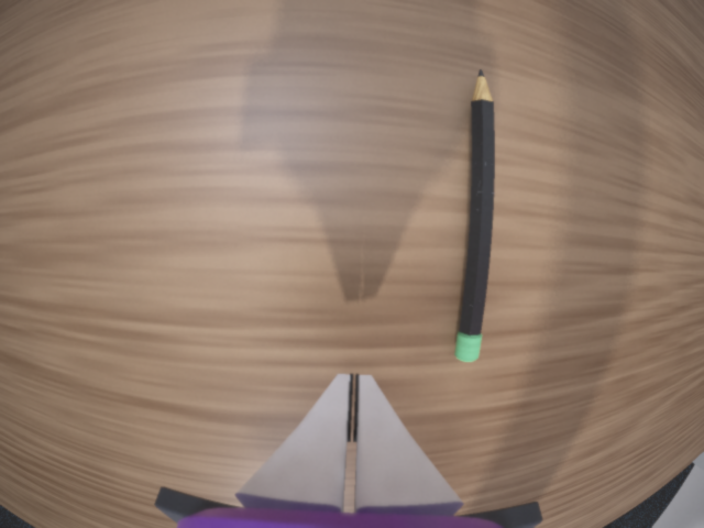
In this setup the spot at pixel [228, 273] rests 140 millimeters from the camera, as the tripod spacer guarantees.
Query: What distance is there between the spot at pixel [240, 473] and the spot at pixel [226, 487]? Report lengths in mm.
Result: 21
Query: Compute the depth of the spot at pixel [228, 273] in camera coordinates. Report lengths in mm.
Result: 140
